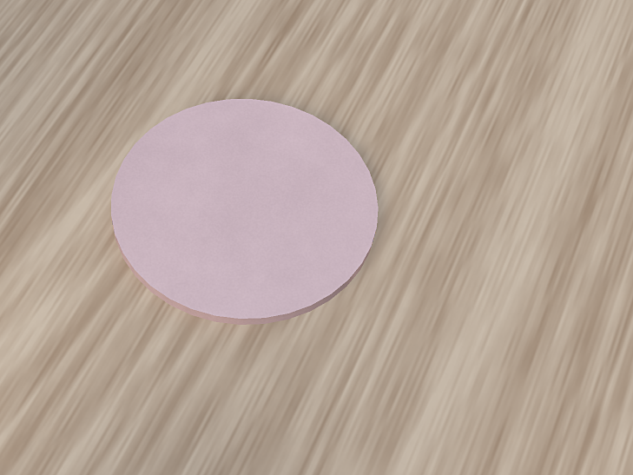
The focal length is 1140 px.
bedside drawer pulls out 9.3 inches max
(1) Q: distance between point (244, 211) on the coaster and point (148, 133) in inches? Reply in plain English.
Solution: 1.9 inches or so.
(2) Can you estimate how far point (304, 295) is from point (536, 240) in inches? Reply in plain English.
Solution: roughly 3.3 inches
